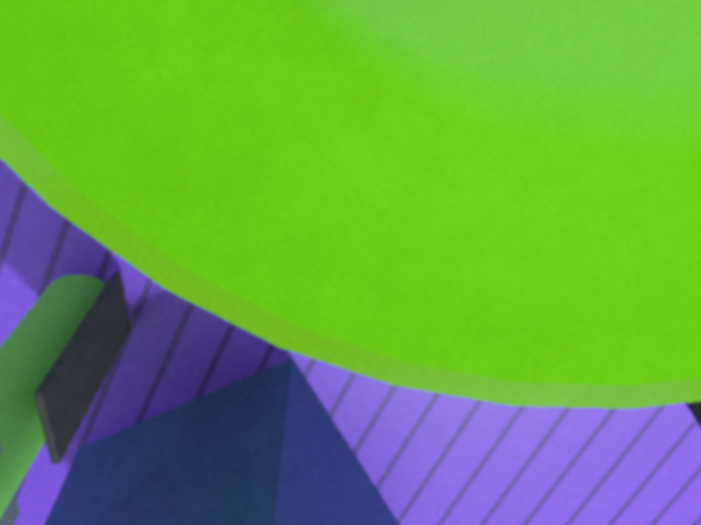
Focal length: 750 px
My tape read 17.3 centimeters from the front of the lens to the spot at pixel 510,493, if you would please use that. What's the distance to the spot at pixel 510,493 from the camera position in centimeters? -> The distance between the lens and the spot at pixel 510,493 is 17.3 centimeters.
